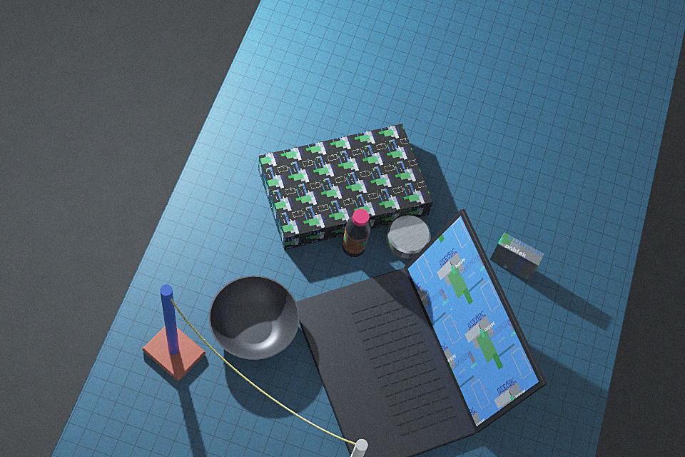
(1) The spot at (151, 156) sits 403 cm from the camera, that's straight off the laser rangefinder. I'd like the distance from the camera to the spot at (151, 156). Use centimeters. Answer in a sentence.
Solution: Along the camera's viewing axis, the spot at (151, 156) is 403 cm out.
